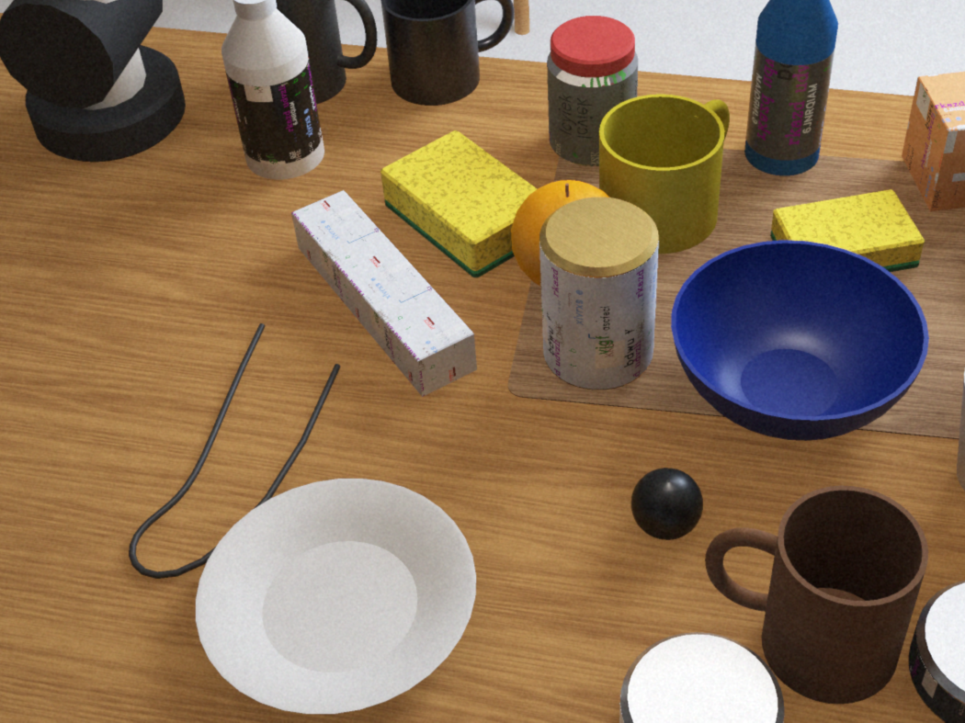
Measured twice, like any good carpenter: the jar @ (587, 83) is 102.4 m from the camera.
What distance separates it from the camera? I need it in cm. That 102.4 m doesn't fit this picture. I'd estimate 102.4 cm.
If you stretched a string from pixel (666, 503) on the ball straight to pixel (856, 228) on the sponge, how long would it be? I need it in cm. around 29.1 cm
